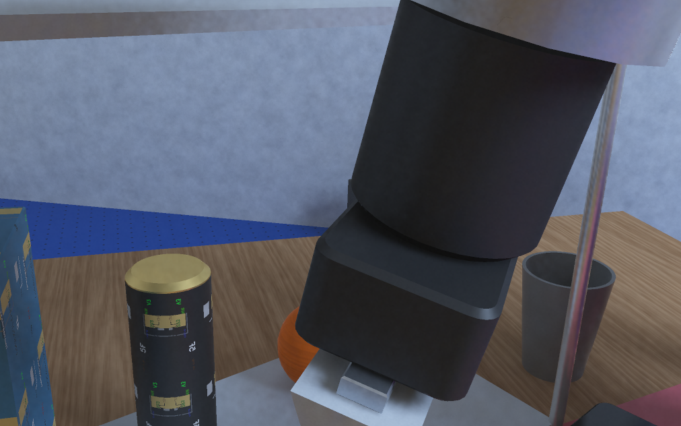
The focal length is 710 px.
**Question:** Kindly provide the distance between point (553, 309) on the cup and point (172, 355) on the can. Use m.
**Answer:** That's roughly 0.303 metres.

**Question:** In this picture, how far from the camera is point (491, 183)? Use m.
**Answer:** I'd say 0.161 metres.

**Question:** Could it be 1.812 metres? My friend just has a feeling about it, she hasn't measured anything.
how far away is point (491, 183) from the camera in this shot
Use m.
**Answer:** Depth: 0.161 metres.

